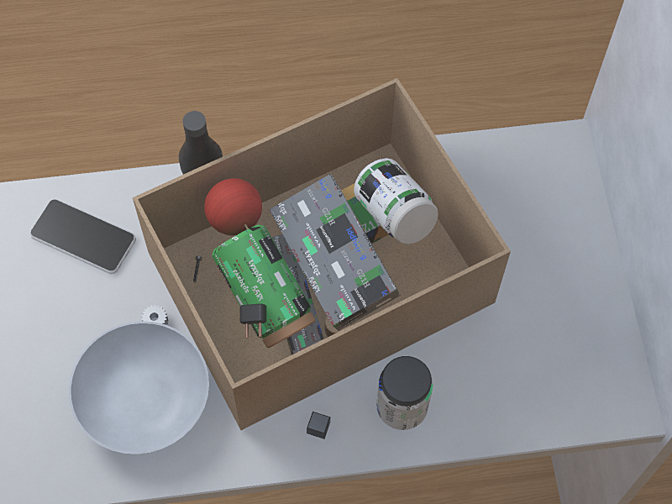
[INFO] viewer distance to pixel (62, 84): 2.83 m
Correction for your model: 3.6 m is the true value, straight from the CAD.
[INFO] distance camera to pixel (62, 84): 3.6 m
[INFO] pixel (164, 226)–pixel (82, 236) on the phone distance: 0.17 m
